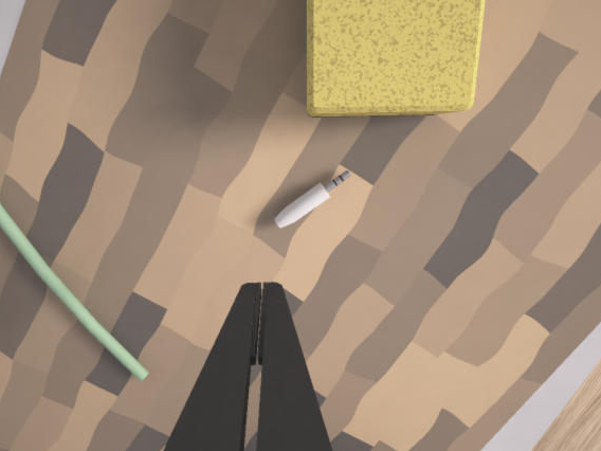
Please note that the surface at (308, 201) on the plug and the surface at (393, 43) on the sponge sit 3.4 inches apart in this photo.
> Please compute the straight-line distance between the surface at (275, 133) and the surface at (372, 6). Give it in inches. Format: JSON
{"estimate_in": 3.1}
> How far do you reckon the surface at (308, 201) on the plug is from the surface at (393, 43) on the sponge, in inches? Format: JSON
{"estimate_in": 3.4}
